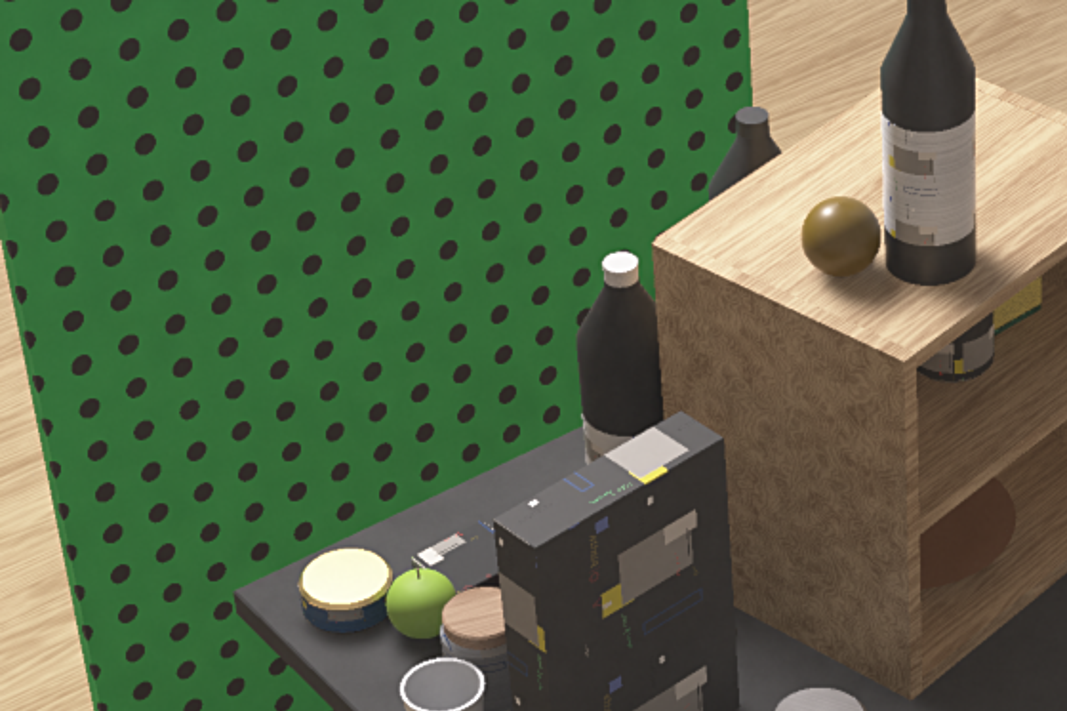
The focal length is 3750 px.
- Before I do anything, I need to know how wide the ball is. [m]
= 0.07
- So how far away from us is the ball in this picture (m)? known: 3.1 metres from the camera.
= 3.1
